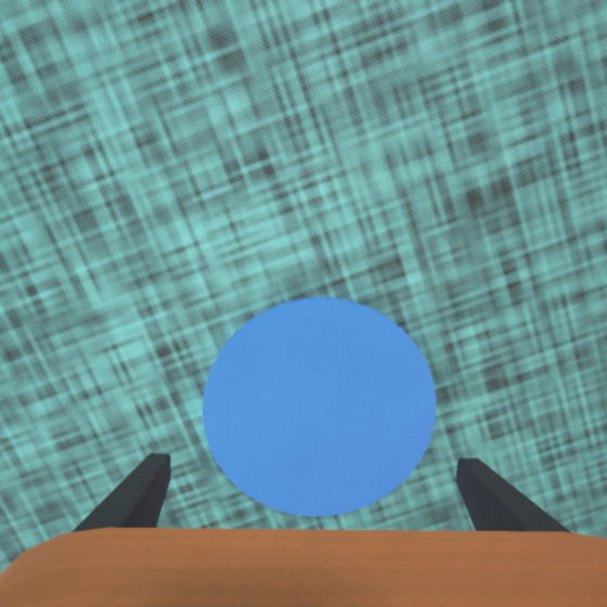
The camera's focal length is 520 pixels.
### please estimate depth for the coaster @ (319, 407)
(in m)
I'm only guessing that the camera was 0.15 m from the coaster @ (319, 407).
approximately 0.2 m

